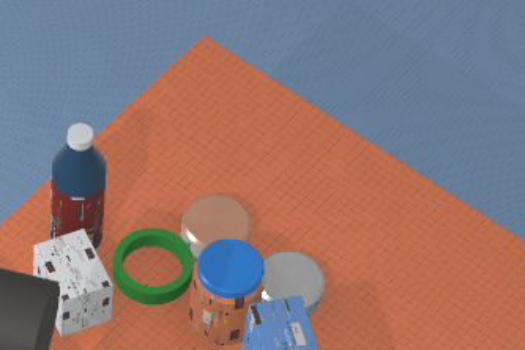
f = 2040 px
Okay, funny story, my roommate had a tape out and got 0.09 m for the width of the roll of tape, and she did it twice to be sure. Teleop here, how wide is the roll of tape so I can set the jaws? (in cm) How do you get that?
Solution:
Physical size ≈ 9.0 cm (from the question)
There's nothing to calculate: the width is 9.0 cm.
